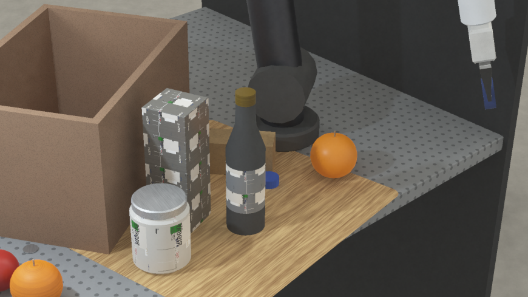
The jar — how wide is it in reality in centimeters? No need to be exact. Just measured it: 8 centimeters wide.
8 centimeters
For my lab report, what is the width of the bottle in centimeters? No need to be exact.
Approx. 6 centimeters
